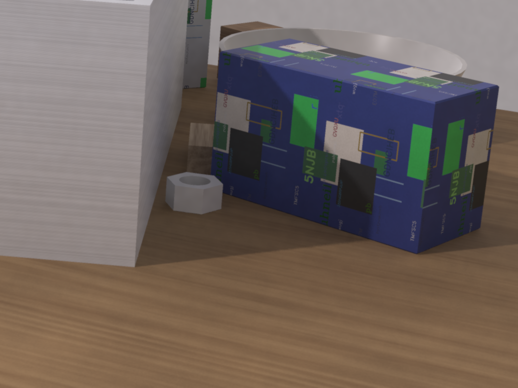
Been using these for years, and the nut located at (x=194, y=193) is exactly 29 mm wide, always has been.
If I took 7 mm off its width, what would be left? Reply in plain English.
Going by the figure you gave, it's 22 mm.
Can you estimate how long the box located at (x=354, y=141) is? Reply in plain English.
144 mm end to end.
